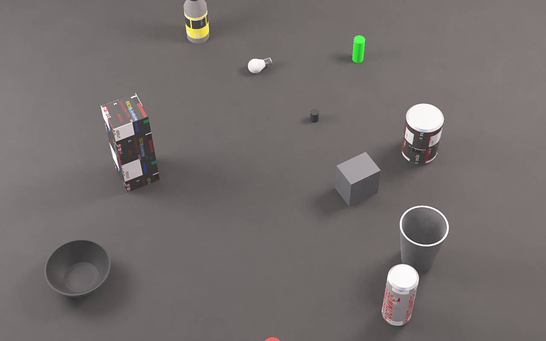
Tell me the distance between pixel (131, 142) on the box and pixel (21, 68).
As the crow flies, pixel (131, 142) on the box to pixel (21, 68) is 0.46 m.
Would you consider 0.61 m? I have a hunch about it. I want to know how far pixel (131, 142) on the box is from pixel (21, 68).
As the crow flies, pixel (131, 142) on the box to pixel (21, 68) is 0.46 m.
